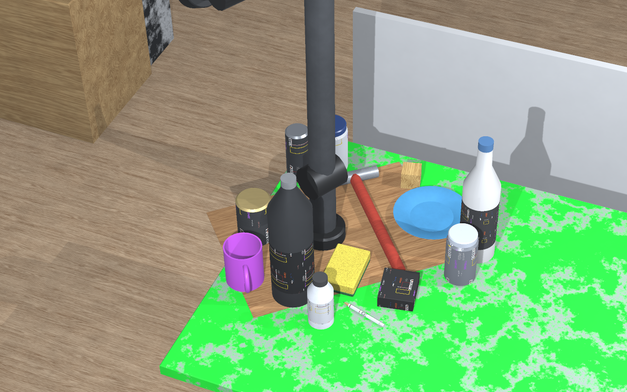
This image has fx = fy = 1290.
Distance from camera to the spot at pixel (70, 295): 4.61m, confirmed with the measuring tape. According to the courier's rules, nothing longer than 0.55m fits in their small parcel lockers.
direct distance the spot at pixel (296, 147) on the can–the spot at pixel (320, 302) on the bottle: 0.57m
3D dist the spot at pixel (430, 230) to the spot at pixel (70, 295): 1.58m
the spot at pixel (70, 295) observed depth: 4.61m
